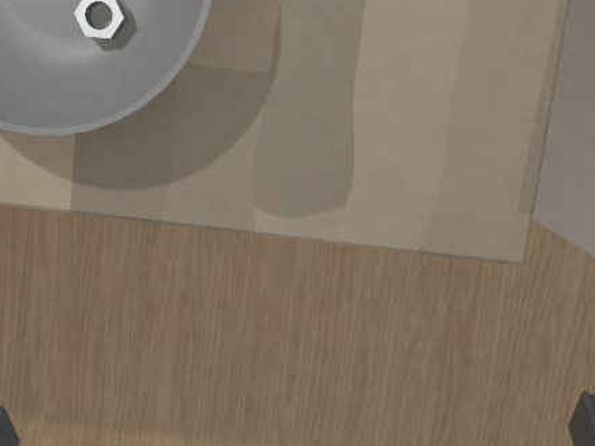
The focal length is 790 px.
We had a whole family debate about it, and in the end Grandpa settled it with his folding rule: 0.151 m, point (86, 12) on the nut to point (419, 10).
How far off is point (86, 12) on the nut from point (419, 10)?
0.151 m
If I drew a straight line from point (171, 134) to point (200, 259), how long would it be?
0.636 m
